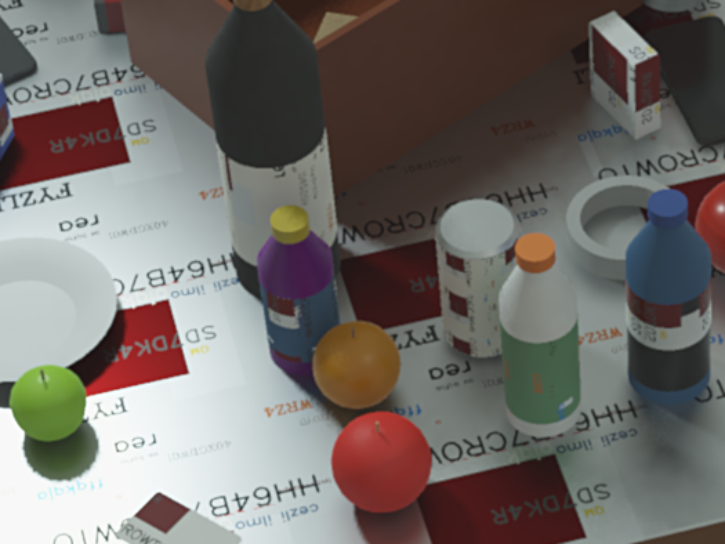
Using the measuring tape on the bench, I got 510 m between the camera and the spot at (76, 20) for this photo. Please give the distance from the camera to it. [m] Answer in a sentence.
About 2.91 m, going by the photo. Is 510 m a typo?
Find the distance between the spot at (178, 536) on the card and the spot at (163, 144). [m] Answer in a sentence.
I'd say 0.44 m.
